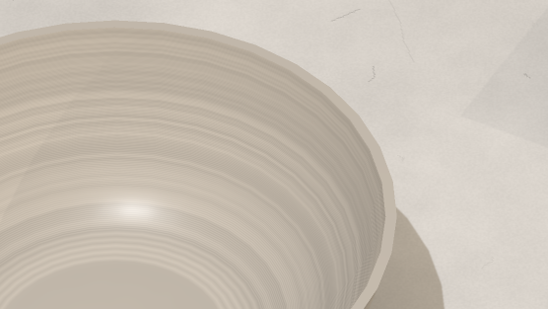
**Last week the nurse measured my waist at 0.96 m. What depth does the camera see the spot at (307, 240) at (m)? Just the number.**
1.3

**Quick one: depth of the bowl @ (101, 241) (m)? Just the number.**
1.33

